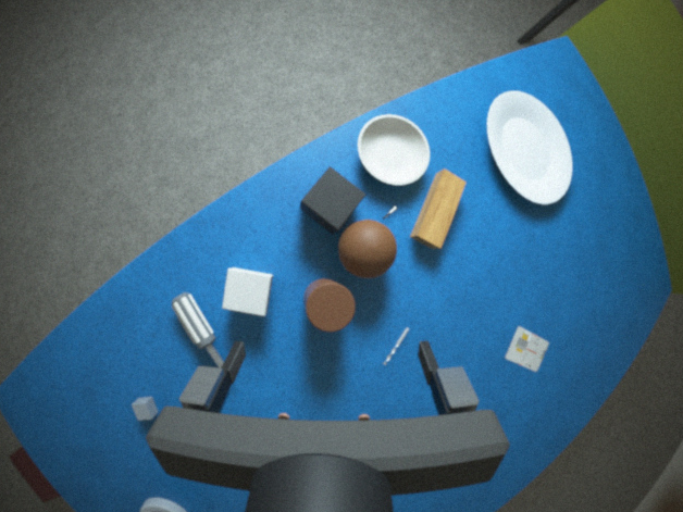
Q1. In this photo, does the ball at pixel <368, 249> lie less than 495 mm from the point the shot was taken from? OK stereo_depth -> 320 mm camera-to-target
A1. yes

